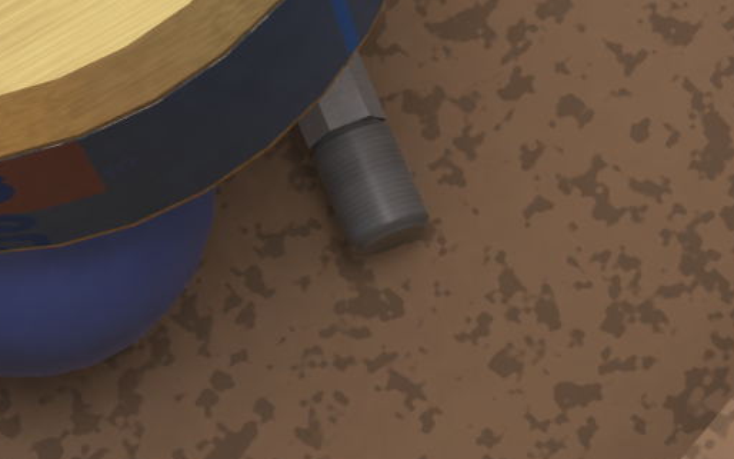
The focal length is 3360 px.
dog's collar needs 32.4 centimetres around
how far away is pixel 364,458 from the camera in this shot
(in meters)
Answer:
0.366
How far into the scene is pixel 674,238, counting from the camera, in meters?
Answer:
0.375
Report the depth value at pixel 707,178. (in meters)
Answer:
0.377
